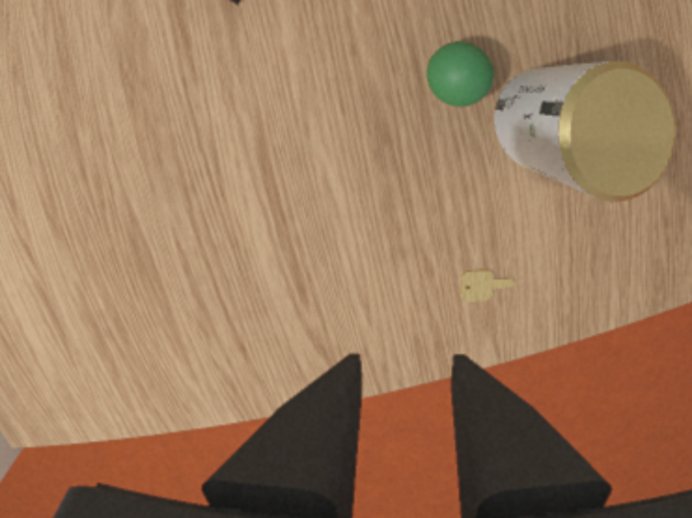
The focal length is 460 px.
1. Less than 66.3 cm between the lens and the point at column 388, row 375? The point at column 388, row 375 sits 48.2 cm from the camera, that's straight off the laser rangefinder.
Yes.
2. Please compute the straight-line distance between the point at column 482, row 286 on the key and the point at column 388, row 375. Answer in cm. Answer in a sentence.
The vector from the point at column 482, row 286 on the key to the point at column 388, row 375 has a length of 14 cm.
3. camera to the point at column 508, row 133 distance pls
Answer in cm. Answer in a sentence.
The camera is separated from the point at column 508, row 133 by 35.6 cm.
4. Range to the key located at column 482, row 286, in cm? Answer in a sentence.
The key located at column 482, row 286 sits 44.3 cm from the camera.
